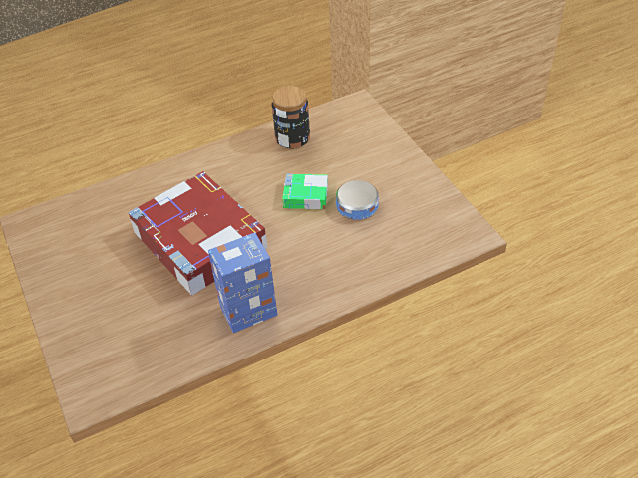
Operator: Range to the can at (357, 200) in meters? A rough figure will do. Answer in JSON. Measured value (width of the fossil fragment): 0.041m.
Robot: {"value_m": 1.6}
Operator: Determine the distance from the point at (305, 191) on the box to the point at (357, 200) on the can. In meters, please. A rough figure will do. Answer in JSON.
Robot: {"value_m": 0.1}
